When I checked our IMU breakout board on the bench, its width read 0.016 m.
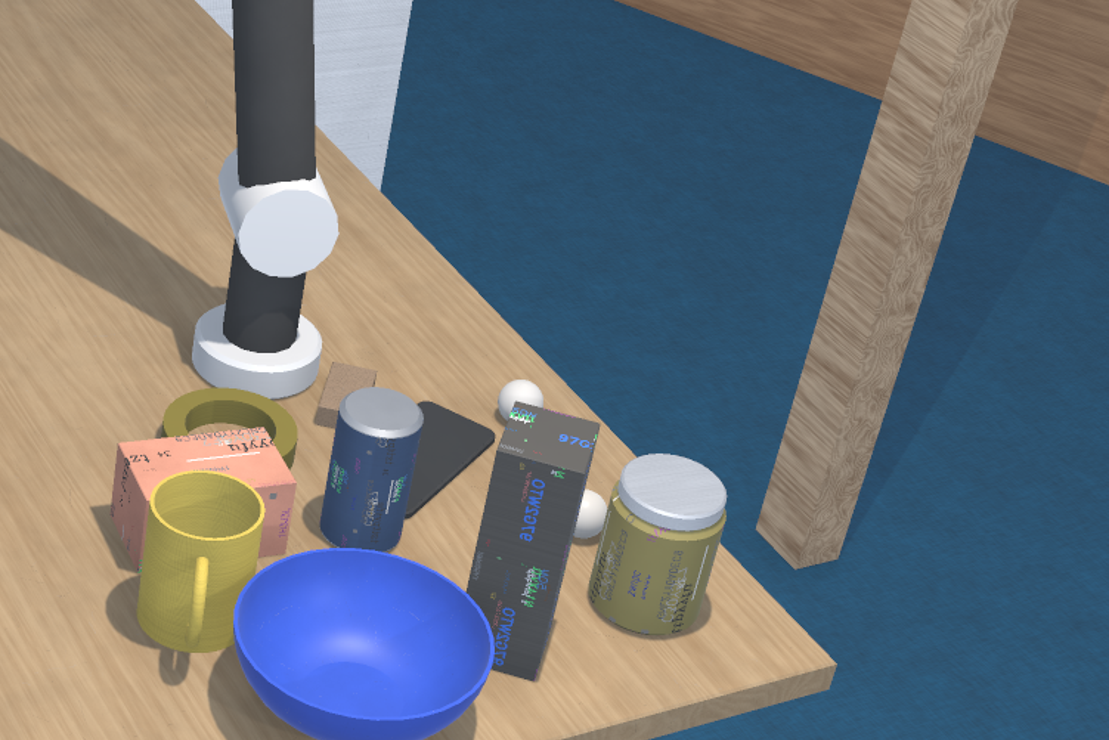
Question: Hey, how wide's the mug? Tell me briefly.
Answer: 0.08 m, roughly.

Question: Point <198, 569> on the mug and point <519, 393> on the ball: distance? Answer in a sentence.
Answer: That's roughly 0.45 m.

